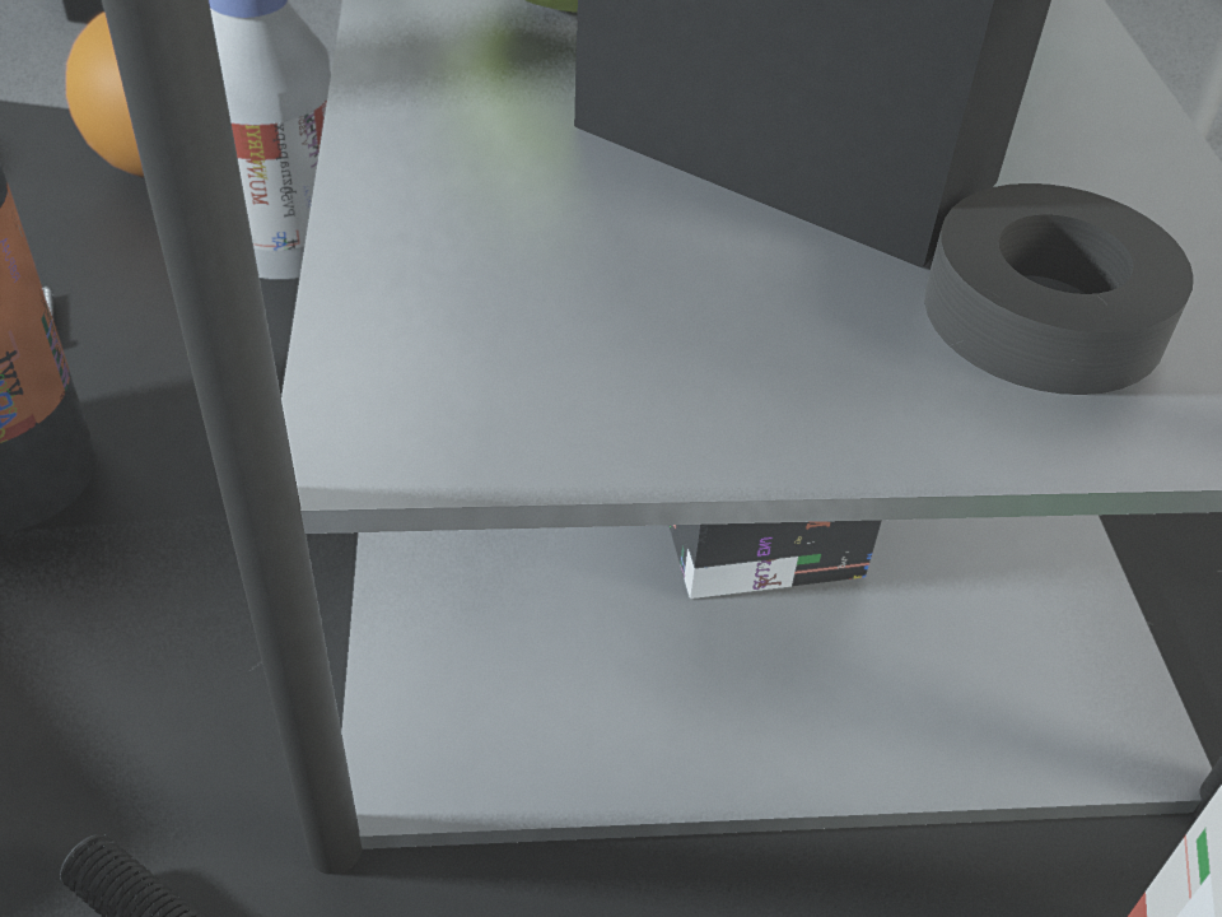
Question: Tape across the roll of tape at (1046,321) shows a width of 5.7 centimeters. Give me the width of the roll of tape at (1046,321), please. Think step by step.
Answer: Real size = 5.7 cm (given)
There's nothing to calculate: the width is 5.7 cm.
